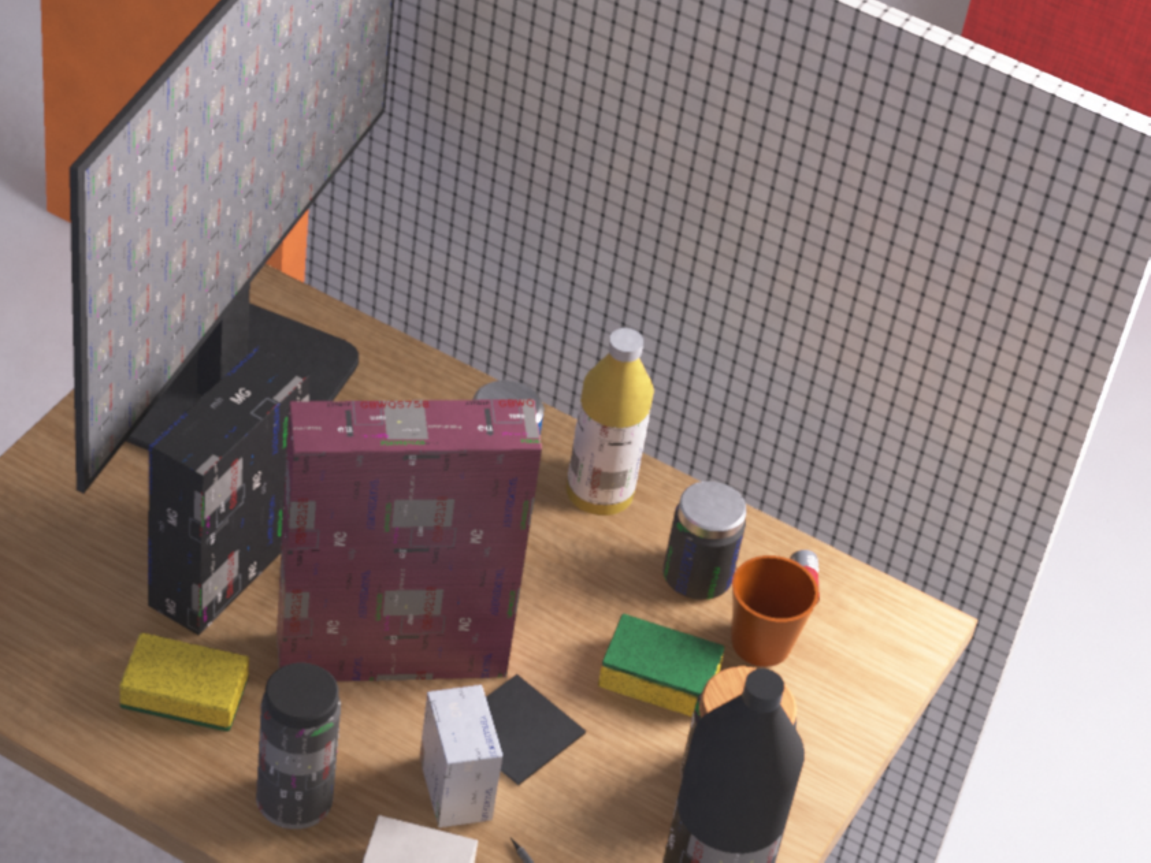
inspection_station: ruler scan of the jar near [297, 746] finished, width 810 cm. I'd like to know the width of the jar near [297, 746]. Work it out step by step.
810 cm can't be right, so I'll go by the picture.
Depth ≈ 224.7 cm
Edges: (258, 743), (336, 748)
Apparent span = √((336 − 258)² + (748 − 743)²) = 78 px
Focal length ≈ 2770 px
Actual span = depth × apparent span / focal length = 224.7 × 78 / 2770 = 6.3 cm
